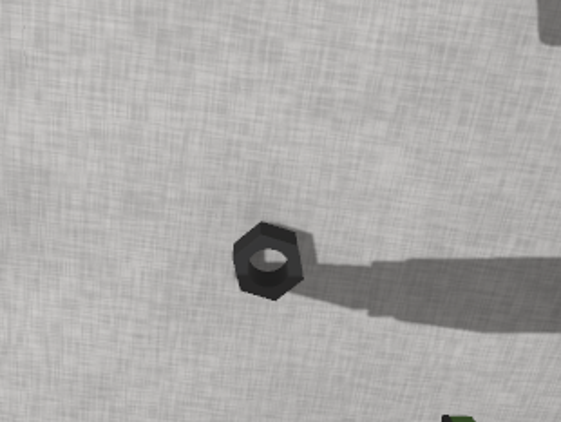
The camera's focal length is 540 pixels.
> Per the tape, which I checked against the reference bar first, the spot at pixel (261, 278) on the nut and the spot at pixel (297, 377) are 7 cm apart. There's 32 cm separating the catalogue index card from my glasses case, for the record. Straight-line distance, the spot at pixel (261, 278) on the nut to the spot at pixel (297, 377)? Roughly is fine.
7 cm.
